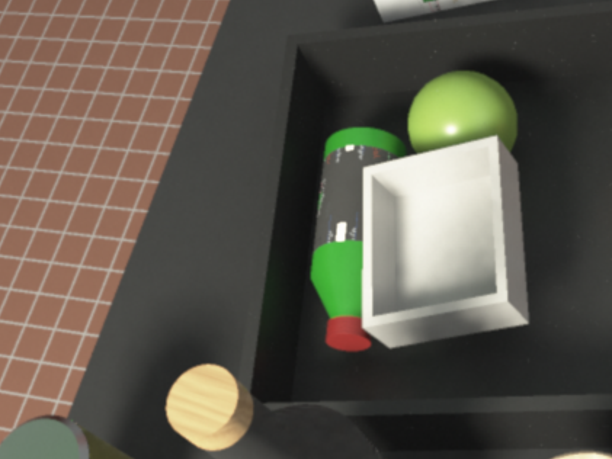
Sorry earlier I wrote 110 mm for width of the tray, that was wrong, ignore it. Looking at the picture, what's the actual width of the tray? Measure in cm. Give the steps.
Depth ≈ 68.9 cm
Edge pixels: (364, 247), (520, 236)
Span in the image = √((520 − 364)² + (247 − 236)²) = 156 px
Focal length ≈ 1080 px
True span = depth × span in the image ÷ focal length = 68.9 × 156 ÷ 1080 = 10.0 cm
